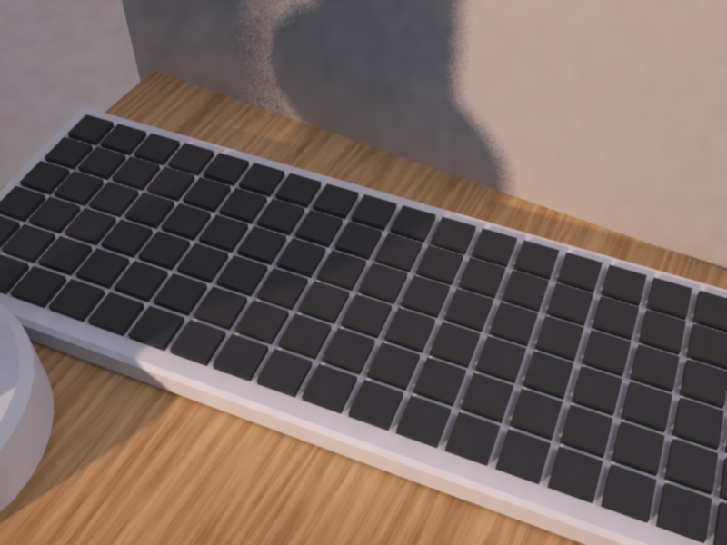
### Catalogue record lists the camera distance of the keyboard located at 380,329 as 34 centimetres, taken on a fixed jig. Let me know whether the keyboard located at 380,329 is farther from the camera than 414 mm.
No

